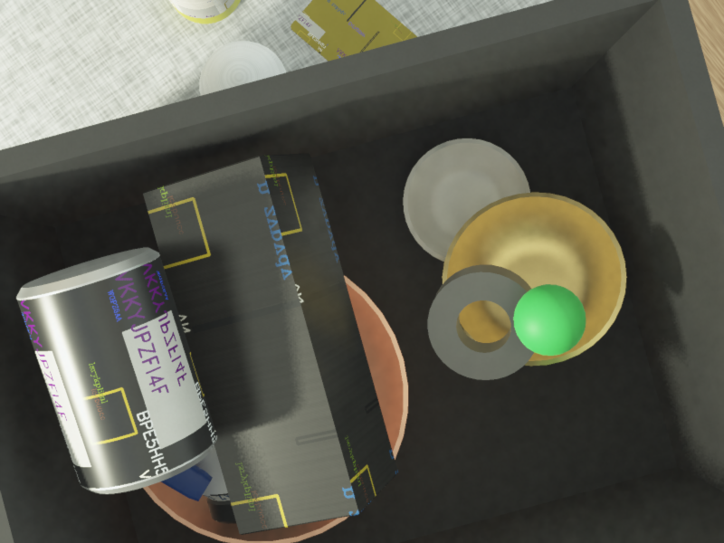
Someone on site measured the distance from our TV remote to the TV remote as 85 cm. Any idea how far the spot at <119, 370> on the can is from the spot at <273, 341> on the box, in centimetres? 8.4 cm.
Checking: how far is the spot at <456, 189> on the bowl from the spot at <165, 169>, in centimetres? 21.1 cm.
